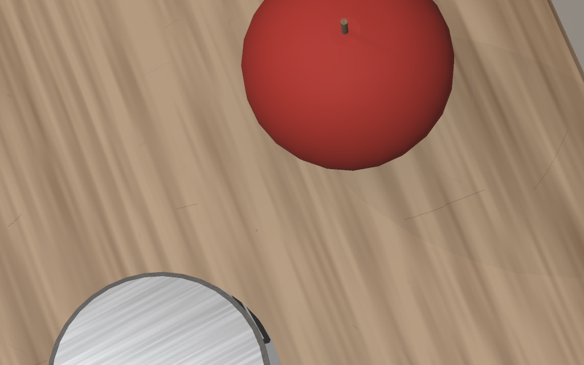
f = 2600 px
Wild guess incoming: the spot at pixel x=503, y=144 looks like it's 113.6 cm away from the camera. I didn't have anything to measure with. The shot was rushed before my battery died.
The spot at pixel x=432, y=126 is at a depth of 97.2 cm.
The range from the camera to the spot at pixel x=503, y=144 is 100.5 cm.
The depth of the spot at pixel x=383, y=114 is 94.6 cm.
